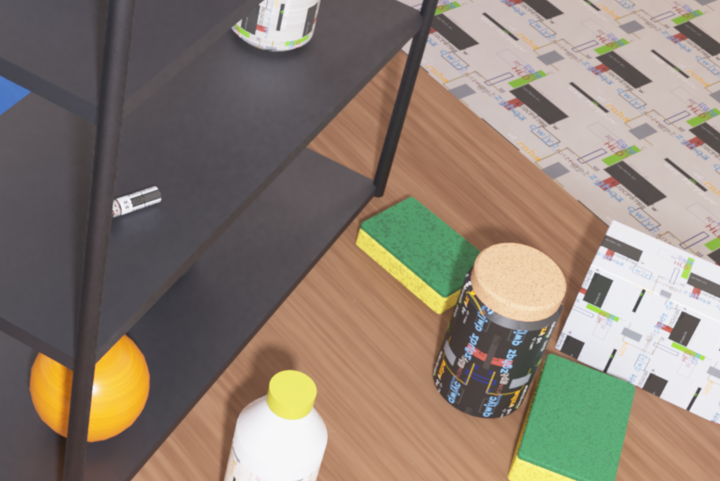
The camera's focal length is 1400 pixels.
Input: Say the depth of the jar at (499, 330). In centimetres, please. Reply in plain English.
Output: 101.4 cm, roughly.
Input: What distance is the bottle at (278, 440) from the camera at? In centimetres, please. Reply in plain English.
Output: Its depth is about 88.5 cm.
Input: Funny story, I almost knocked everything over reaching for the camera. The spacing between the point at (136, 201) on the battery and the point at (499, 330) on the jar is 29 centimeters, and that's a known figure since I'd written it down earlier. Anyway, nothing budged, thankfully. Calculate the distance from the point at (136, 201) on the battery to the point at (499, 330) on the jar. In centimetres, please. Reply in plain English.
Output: No need to estimate: it's 29 cm.
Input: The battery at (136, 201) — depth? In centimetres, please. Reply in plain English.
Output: It's 89.1 cm away.
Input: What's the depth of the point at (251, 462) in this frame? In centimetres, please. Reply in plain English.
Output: 90 cm from the camera.
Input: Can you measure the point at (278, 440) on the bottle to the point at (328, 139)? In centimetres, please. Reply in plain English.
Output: I get 46.8 cm.
